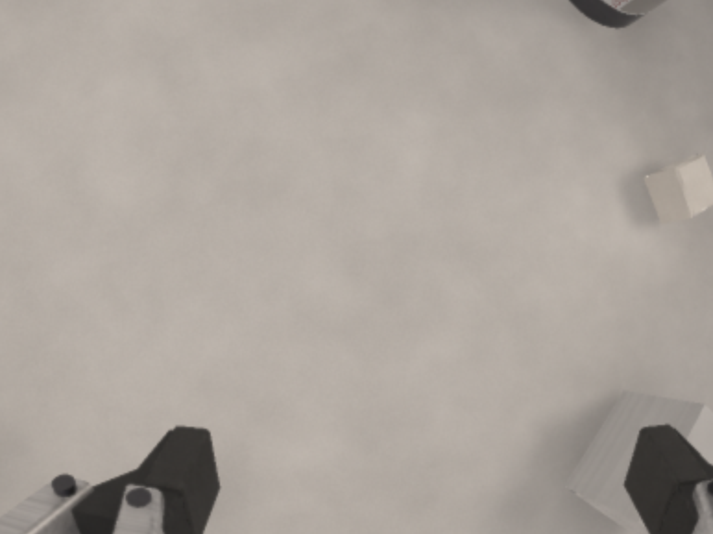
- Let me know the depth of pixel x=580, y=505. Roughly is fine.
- I'd say 20 cm.
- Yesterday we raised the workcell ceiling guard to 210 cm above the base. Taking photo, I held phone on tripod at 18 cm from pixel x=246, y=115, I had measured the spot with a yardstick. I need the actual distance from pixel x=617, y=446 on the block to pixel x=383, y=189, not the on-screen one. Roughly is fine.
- It comes to 13 cm.
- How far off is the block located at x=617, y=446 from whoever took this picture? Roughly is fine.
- That's 19 cm.
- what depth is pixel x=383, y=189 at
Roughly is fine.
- 19 cm.
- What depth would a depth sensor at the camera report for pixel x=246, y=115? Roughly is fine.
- It's 18 cm away.
